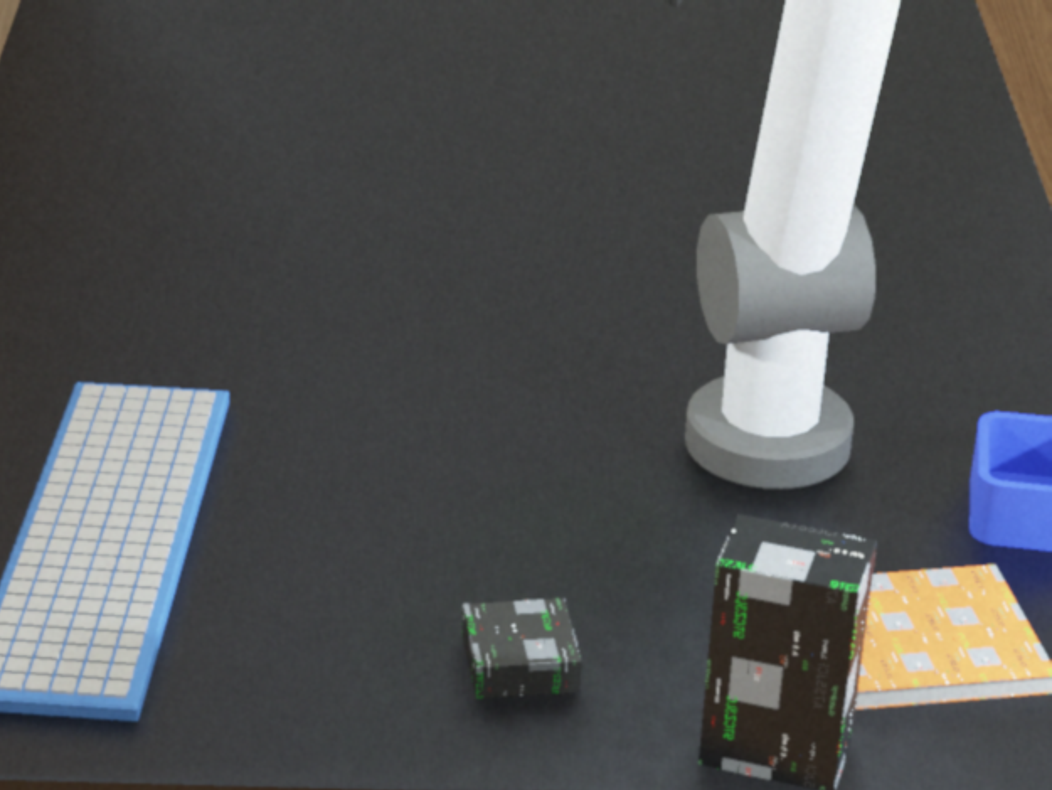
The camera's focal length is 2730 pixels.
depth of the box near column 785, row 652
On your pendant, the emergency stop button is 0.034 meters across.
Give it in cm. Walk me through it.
Physical size ≈ 10.2 cm
Opposite edges: (709, 643), (861, 663)
Apparent size = √((861 − 709)² + (663 − 643)²) = 153 px
Distance from the camera = focal length × physical size ÷ apparent size = 2730 × 10.2 ÷ 153 = 182.0 cm
